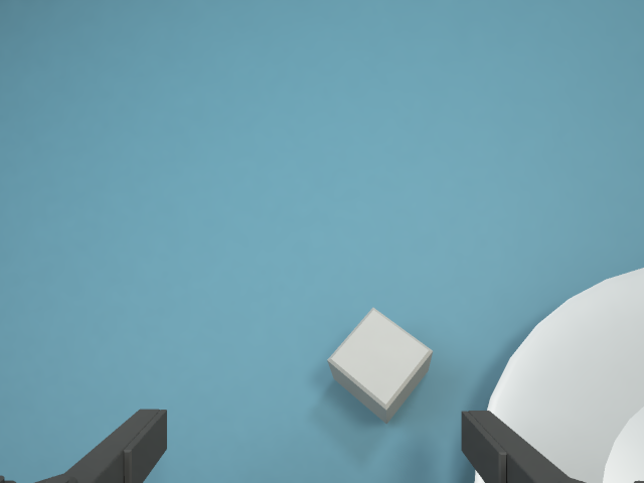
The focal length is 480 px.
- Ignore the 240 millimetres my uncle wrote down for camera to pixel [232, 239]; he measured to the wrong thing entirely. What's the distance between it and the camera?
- The distance between the lens and pixel [232, 239] is 267 millimetres.
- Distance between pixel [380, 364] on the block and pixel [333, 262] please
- A straight line from pixel [380, 364] on the block to pixel [333, 262] would be 74 millimetres long.
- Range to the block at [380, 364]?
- The block at [380, 364] has a depth from the camera of 191 millimetres.
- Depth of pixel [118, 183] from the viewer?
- The distance from the camera to pixel [118, 183] is 301 millimetres.
